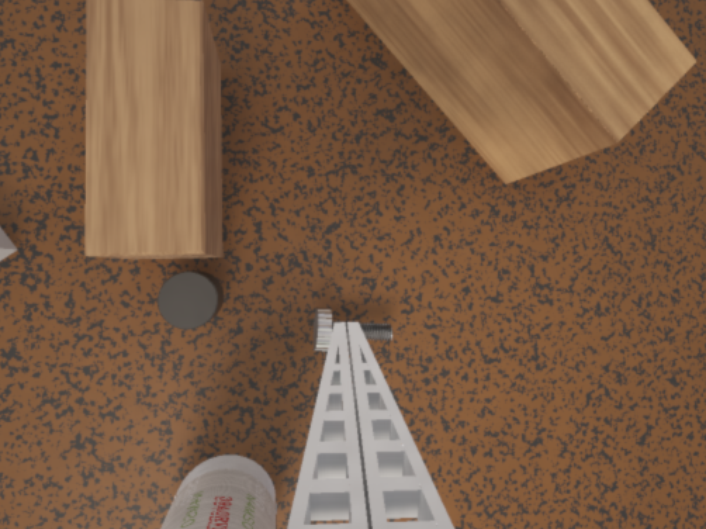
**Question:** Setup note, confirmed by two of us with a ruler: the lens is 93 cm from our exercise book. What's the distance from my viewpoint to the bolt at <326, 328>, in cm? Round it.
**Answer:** It's roughly 20 cm from the lens.

